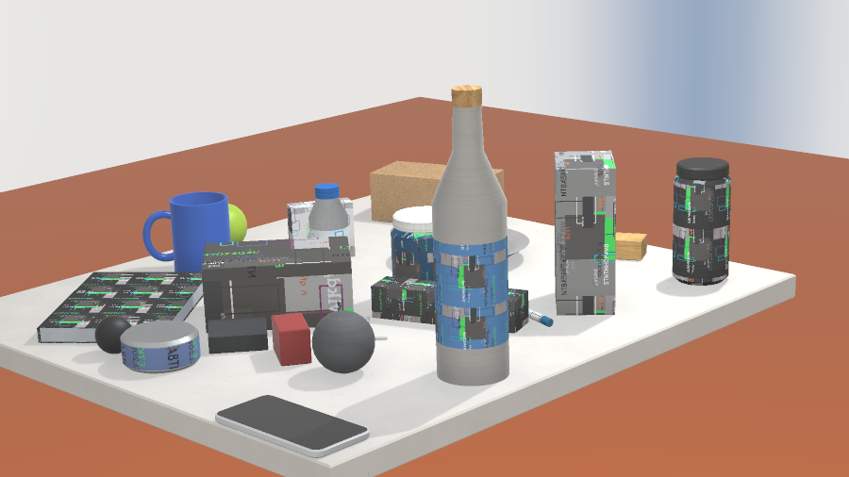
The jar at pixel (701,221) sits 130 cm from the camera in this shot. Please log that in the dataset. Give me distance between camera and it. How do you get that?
Depth = 130.0 cm (given)
There's nothing to calculate: the depth is 130.0 cm.
